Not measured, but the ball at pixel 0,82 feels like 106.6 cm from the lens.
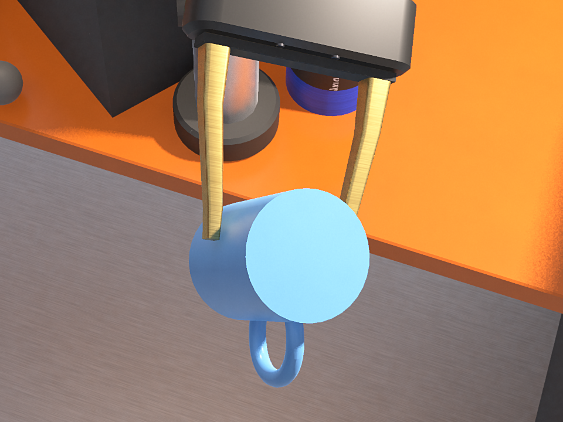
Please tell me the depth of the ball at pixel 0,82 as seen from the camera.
110.1 cm

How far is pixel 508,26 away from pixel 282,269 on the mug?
68.7 cm

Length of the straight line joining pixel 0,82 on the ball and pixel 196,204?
91.3 cm

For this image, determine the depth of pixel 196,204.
199.9 cm

